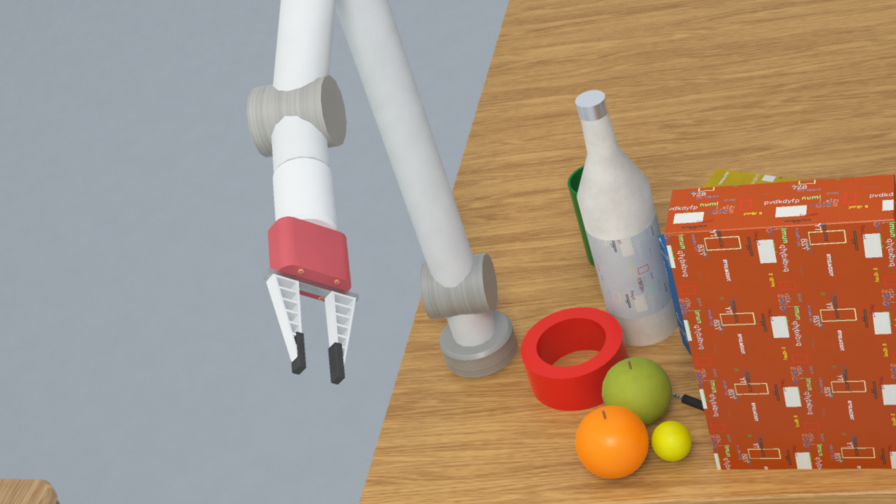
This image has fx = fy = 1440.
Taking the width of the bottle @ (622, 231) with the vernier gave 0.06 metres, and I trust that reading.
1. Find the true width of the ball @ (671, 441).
0.03 metres
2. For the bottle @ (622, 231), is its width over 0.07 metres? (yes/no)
no
